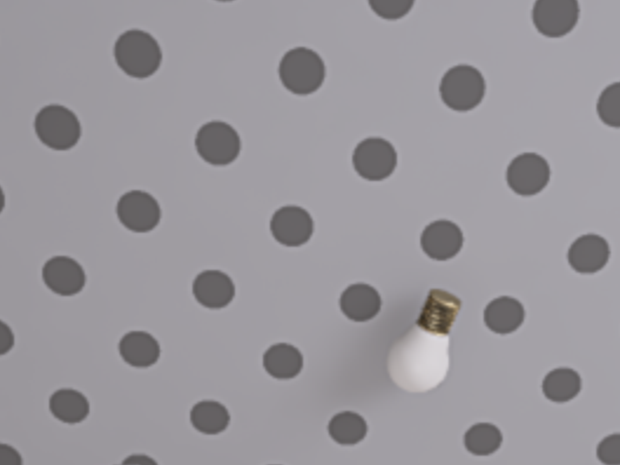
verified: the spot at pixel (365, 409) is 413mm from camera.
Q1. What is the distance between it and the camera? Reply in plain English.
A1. It's 413mm.

